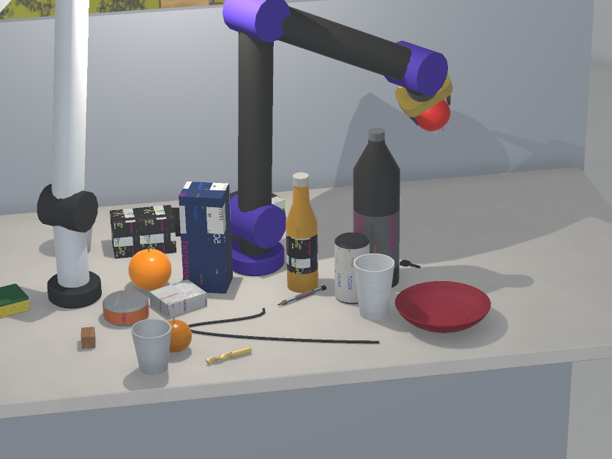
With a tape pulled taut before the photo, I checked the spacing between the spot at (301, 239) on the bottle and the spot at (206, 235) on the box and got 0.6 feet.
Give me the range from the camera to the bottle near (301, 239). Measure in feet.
Depth: 10.6 feet.
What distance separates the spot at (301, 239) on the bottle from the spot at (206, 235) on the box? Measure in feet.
Straight line: 0.6 feet.
